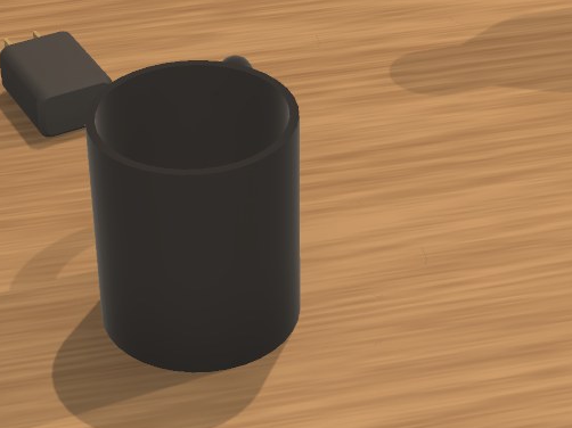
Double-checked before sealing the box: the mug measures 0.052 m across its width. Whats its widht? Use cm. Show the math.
Actual size = 5.2 cm (from the question)
There's nothing to calculate: the width is 5.2 cm.
